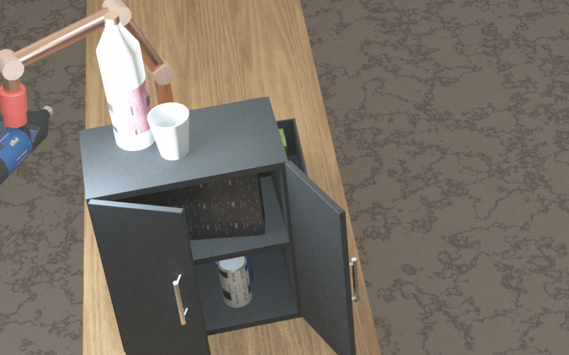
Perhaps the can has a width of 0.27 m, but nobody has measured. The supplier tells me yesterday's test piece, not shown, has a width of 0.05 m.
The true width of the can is 0.06 m.
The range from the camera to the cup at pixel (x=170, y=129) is 2.59 m.
